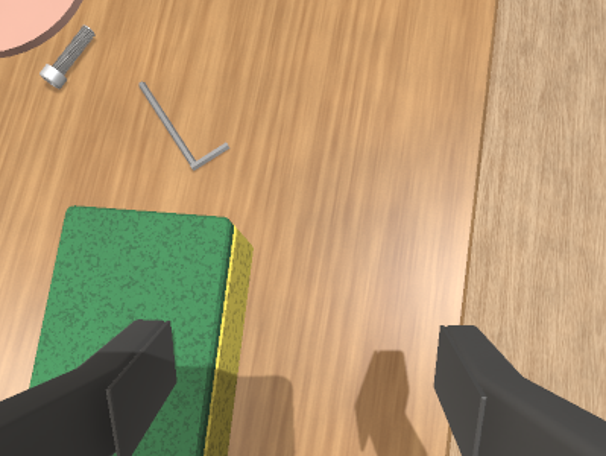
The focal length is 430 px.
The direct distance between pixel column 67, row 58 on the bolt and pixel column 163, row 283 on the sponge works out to 13 cm.
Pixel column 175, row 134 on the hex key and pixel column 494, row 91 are 90.9 cm apart.
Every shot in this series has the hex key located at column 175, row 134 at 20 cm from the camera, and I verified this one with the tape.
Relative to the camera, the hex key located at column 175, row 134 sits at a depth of 20 cm.
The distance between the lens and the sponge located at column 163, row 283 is 14.3 cm.
